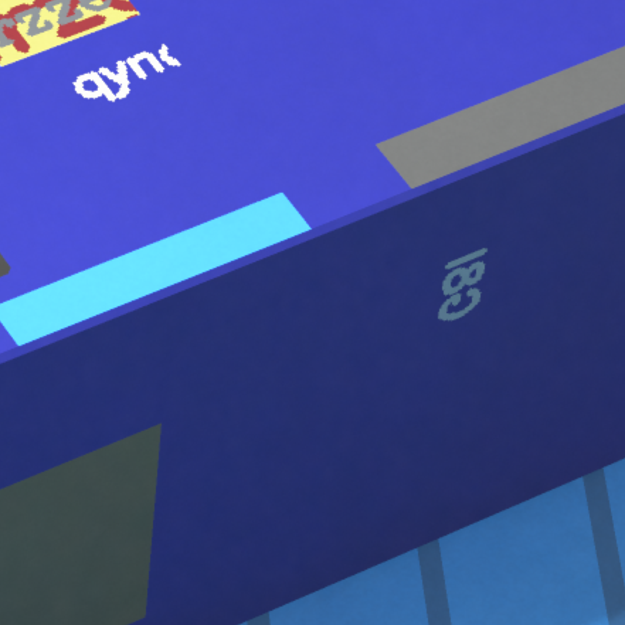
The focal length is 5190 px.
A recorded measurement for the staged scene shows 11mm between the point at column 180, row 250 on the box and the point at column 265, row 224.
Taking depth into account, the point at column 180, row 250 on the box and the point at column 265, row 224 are 11mm apart.
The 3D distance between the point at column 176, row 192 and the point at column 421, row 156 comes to 30mm.
